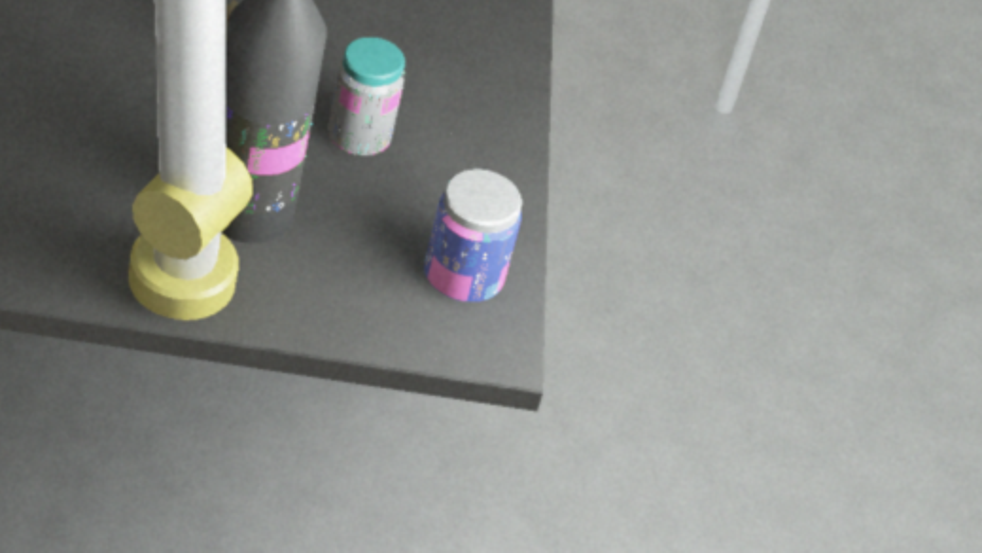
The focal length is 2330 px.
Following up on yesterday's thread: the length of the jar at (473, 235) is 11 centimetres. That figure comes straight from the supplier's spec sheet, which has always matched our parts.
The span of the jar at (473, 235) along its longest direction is 11 centimetres.
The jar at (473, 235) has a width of 7 centimetres.
